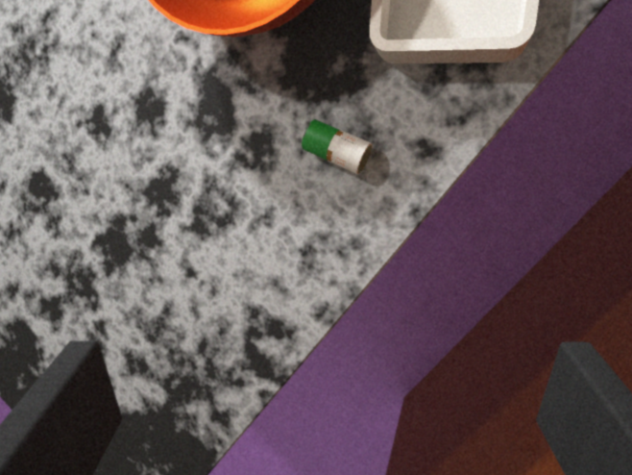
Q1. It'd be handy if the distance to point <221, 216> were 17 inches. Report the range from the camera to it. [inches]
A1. 15 inches.

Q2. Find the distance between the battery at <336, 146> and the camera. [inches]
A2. Around 12.3 inches.

